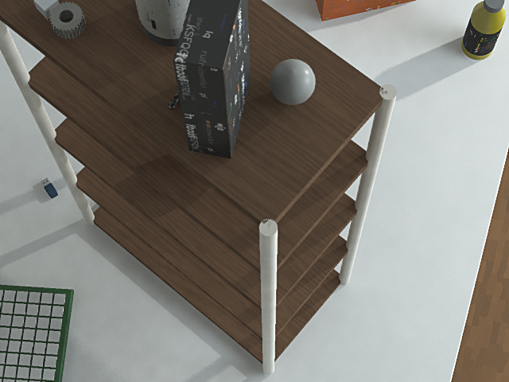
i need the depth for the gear ~40.4 inches
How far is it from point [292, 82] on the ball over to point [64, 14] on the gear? ~9.5 inches
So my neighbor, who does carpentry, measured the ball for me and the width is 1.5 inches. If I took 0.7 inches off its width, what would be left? 0.8 inches
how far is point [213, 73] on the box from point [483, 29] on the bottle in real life ~33.6 inches
